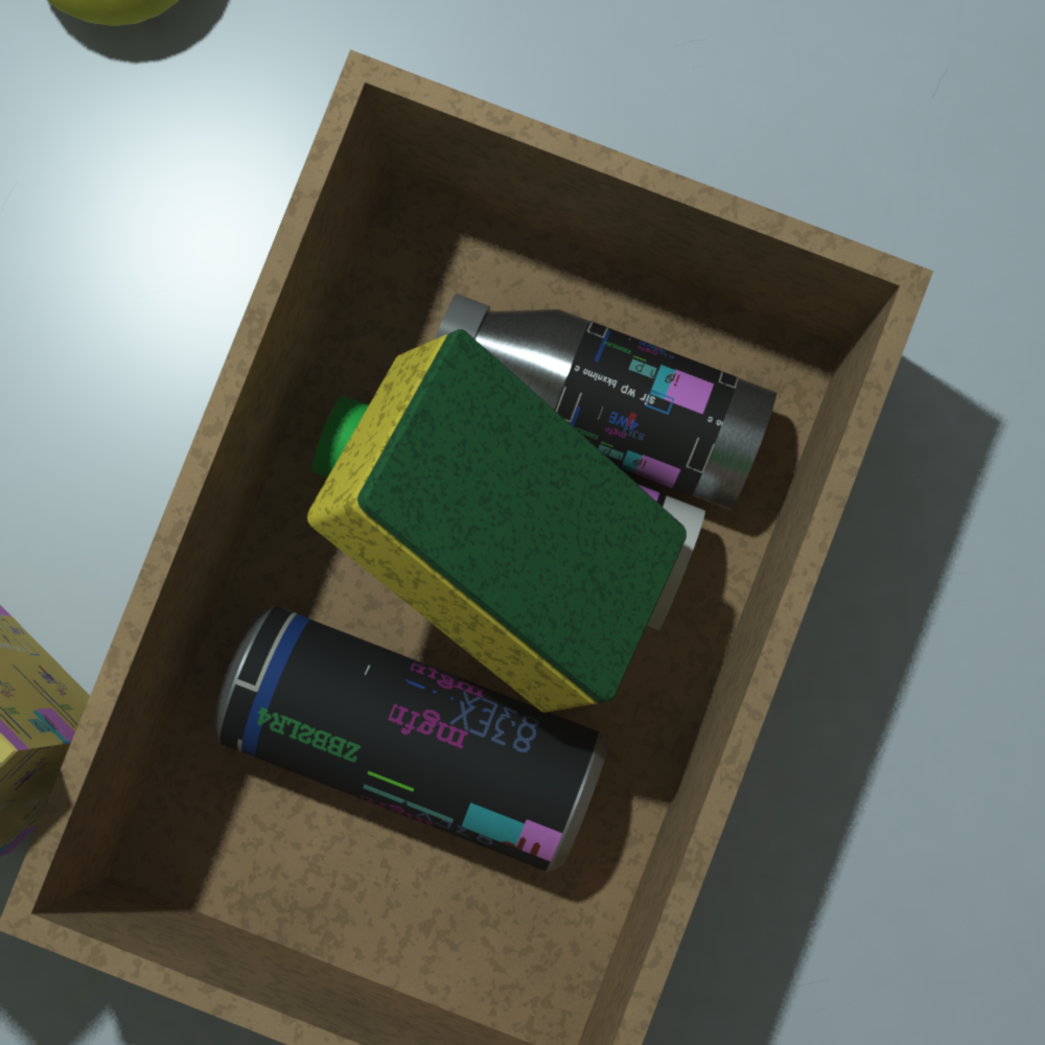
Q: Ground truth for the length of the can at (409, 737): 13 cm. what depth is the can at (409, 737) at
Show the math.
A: True size = 13.0 cm (as stated)
Edges: (229, 667), (587, 807)
Size in pixels = sqrt((587 - 229)^2 + (807 - 667)^2) = 384 px
Focal length ≈ 2020 px
Distance = focal length * true size / size in pixels = 2020 * 13.0 / 384 = 68.4 cm
